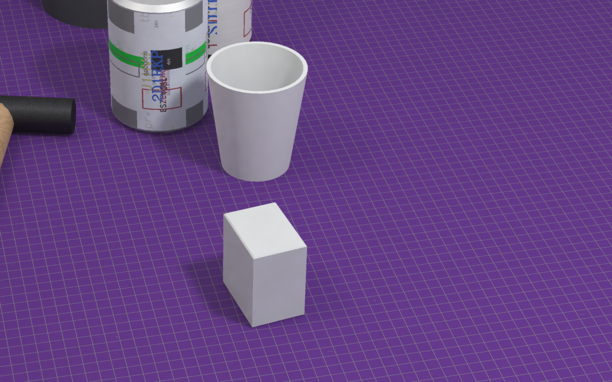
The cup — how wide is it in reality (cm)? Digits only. 6.3
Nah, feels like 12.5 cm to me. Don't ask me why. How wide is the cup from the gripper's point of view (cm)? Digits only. 6.3
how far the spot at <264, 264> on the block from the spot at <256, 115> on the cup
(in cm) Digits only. 15.6
